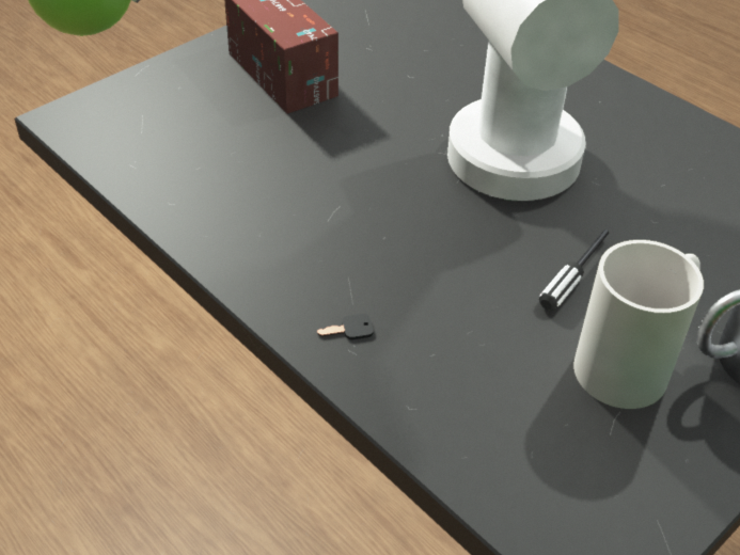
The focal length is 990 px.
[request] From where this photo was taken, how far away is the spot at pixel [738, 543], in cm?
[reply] 170.6 centimeters
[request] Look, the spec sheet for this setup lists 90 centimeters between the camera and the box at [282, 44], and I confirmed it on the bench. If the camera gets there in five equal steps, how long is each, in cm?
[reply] 18 centimeters
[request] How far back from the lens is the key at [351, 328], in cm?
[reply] 75.1 centimeters
